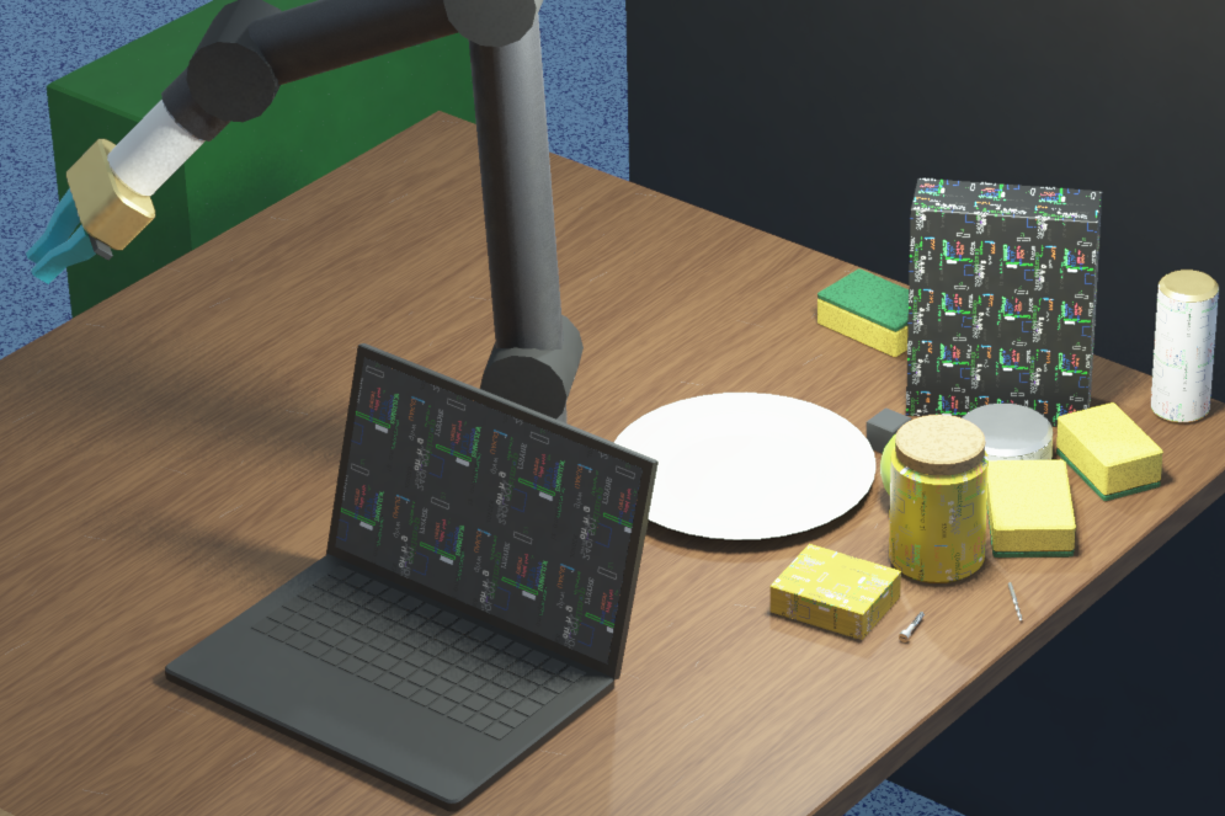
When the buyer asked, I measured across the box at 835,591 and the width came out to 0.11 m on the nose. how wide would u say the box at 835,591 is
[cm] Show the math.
Actual size ~ 11.0 cm (your figure)
So the width is 11.0 cm.
